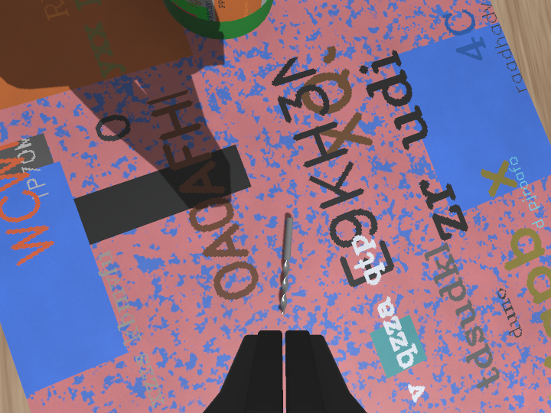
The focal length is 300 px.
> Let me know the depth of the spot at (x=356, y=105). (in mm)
181 mm.
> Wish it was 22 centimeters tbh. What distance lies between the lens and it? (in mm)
181 mm.
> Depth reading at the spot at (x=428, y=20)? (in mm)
192 mm.
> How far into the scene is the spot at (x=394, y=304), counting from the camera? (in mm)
173 mm.
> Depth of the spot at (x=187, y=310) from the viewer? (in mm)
159 mm.
